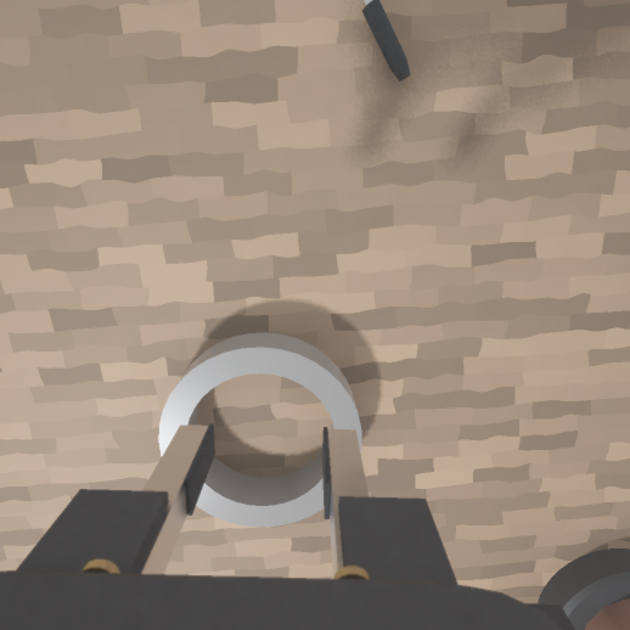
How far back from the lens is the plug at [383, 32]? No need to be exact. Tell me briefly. Depth: 7 in.
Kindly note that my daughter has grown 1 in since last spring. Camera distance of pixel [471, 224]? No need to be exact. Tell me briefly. 8 in, roughly.
